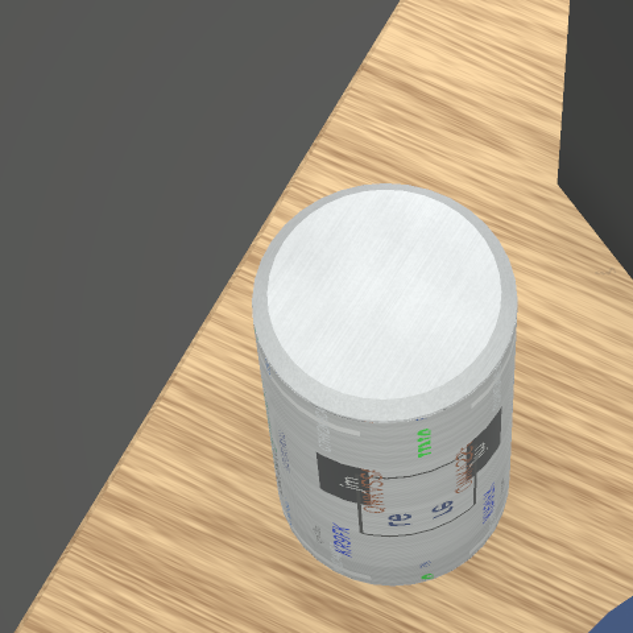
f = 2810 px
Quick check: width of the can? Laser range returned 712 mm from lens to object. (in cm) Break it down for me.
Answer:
Depth = 71.2 cm (your figure)
Edge pixels: (263, 384), (513, 384)
Apparent span = 513 - 263 = 250 px
Actual span = depth * apparent span / focal length = 71.2 * 250 / 2810 = 6.3 cm
